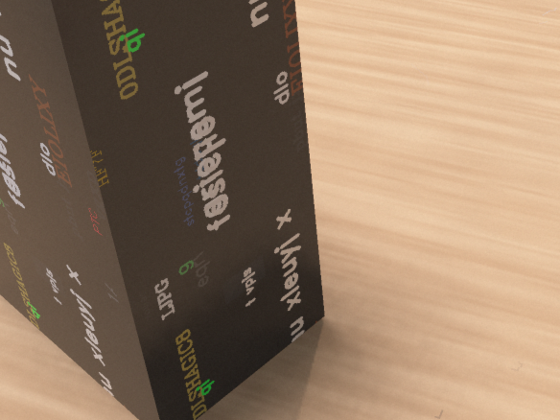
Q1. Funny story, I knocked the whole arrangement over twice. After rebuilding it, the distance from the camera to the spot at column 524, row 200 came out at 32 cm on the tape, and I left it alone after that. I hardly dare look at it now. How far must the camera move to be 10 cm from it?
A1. Going by the figure you gave, it's 22 cm.

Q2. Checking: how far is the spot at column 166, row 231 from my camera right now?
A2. That's 23.1 cm.

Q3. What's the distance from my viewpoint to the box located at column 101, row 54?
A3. It's 19.6 cm away.

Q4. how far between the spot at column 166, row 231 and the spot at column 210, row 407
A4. Straight line: 6.2 cm.

